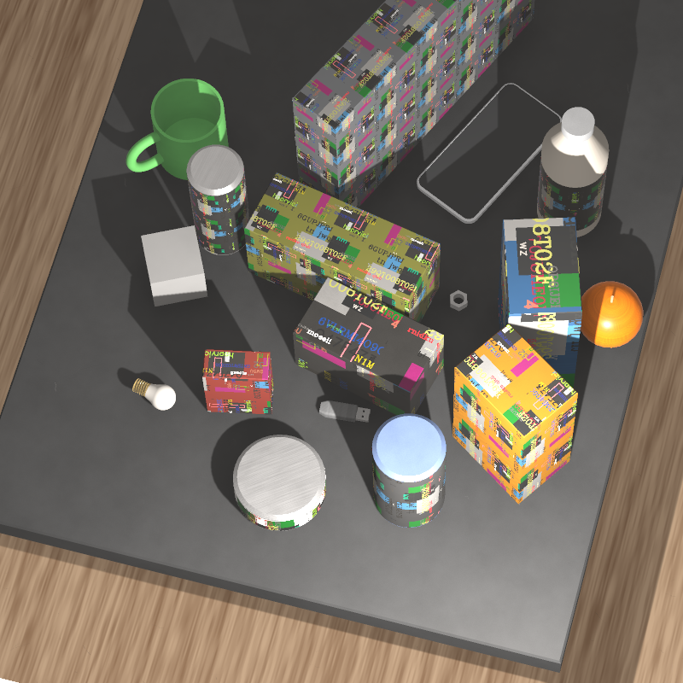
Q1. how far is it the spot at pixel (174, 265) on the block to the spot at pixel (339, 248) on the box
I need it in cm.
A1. 16 centimeters

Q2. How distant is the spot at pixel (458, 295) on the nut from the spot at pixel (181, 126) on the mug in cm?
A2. Straight line: 33 centimeters.

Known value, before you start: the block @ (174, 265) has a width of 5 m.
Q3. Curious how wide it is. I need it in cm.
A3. It looks closer to 5 centimeters, so I'd double-check that 5 m.

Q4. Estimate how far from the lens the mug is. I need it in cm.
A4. Somewhere near 295 centimeters.

